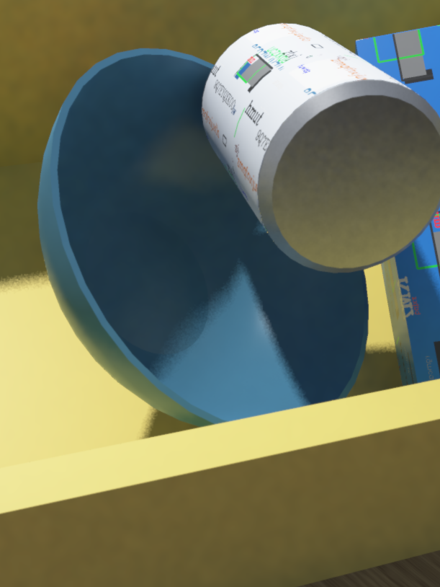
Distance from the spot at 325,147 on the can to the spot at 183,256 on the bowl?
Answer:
13.4 cm.
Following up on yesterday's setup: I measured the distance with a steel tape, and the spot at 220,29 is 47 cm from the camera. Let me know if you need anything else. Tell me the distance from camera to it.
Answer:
47 cm.
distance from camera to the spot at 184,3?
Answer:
44.9 cm.
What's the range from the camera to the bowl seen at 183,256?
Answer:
40.3 cm.
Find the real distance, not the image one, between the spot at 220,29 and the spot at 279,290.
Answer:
16.3 cm.
